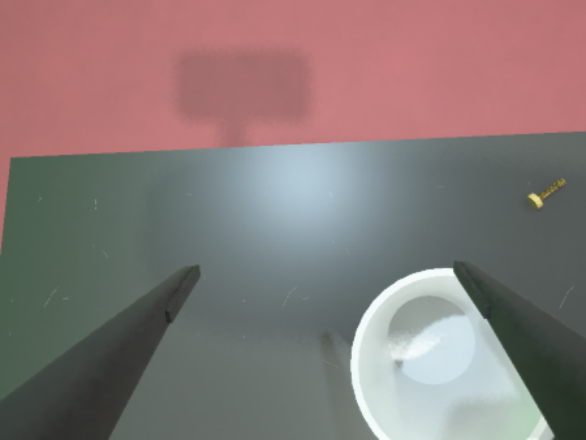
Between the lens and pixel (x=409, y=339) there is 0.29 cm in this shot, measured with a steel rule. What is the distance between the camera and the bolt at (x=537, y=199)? around 0.283 m
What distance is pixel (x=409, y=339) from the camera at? That 0.29 cm doesn't fit this picture. I'd estimate 0.294 m.
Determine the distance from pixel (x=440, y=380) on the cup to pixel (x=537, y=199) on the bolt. around 0.121 m
